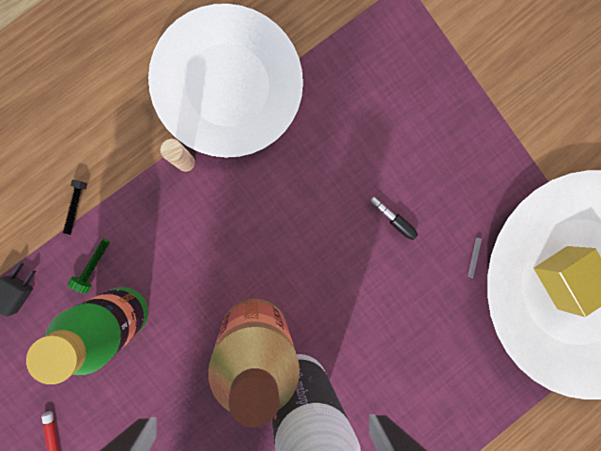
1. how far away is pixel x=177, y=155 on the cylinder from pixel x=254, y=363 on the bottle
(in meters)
~0.168 m
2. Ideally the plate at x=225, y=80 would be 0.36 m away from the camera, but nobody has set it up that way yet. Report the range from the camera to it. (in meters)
Estimated at 0.362 m.
